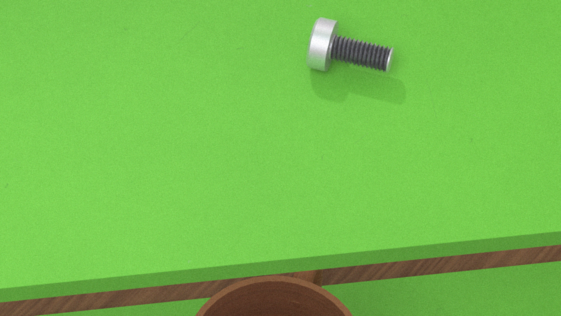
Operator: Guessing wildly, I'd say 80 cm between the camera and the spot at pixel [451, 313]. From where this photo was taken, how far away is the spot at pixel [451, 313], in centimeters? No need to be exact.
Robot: roughly 88 cm
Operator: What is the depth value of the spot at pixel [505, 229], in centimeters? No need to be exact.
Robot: roughly 58 cm
